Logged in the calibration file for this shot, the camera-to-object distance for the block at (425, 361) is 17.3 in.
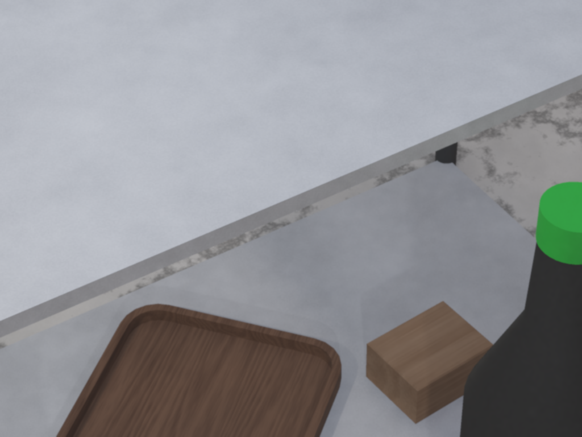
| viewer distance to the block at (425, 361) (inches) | 17.3 |
